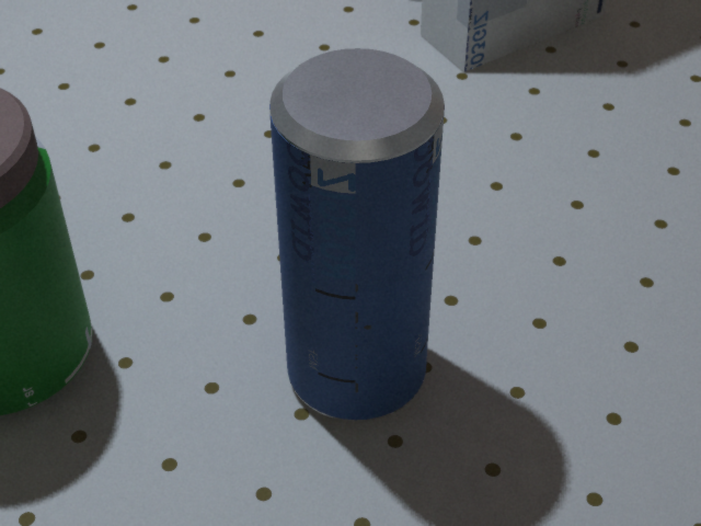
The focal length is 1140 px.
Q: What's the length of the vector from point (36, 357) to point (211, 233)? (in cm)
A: Approximately 11 centimeters.
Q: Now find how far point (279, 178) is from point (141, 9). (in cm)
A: Approximately 29.5 centimeters.
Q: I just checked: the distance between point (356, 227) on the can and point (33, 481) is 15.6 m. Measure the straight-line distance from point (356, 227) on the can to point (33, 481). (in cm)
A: Roughly 15.6 centimeters. The 15.6 m figure must have the wrong number or unit.
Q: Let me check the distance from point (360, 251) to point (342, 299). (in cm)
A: Approximately 2.3 centimeters.
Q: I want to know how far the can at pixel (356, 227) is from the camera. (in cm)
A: Approximately 34.7 centimeters.
